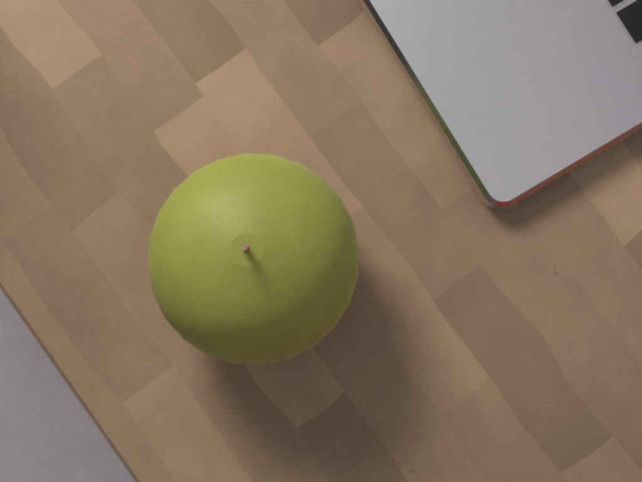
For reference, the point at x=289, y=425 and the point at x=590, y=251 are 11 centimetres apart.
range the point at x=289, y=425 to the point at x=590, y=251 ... 11 centimetres
